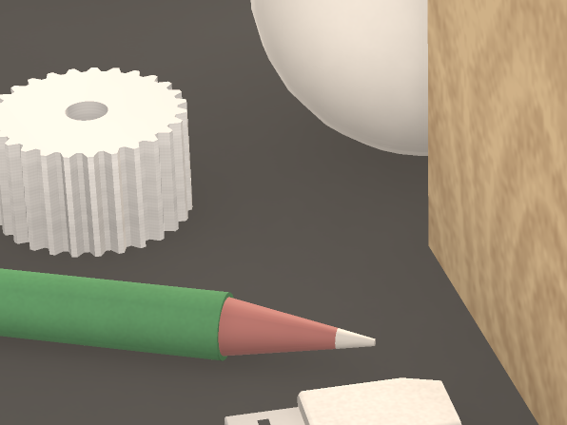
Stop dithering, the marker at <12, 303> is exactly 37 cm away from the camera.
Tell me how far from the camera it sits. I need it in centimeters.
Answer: 37 cm
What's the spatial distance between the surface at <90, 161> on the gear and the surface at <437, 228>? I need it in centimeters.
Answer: 5.8 cm
